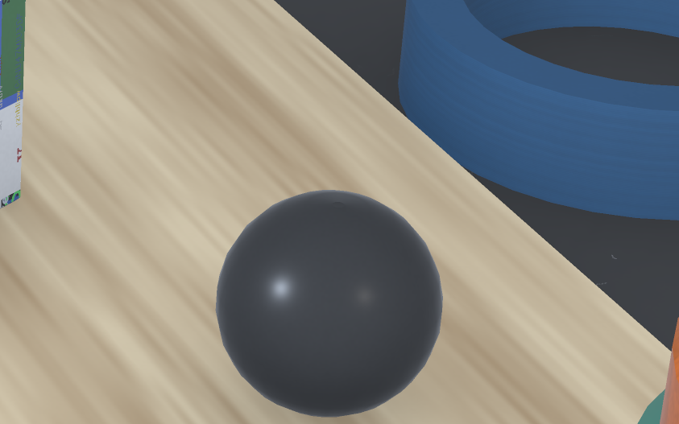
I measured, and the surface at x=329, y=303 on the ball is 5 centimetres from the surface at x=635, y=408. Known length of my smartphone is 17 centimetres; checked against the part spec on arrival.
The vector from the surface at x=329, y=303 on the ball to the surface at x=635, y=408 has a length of 5 centimetres.
